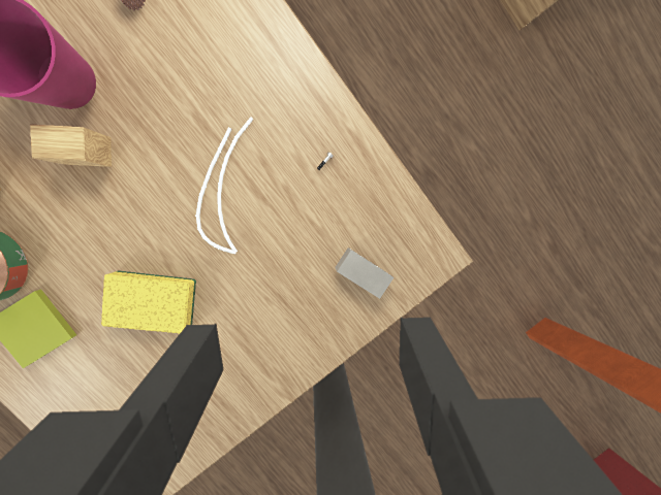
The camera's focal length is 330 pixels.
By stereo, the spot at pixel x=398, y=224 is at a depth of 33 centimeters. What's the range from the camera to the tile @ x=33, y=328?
31 centimeters
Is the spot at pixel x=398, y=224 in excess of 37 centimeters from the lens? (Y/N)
N
